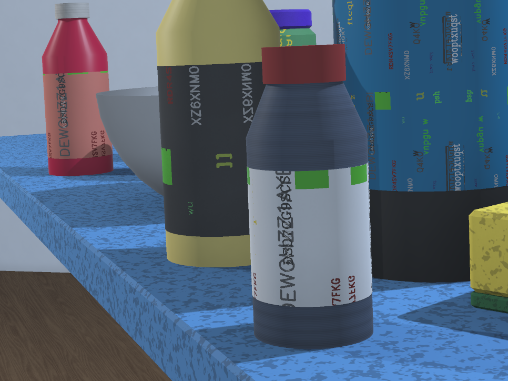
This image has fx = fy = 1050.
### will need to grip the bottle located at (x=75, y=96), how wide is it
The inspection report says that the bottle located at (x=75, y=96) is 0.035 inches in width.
That 0.035 inches doesn't fit this picture. I'd estimate 2.2 inches.

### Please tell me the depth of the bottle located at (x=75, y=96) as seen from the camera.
Its depth is about 35.6 inches.

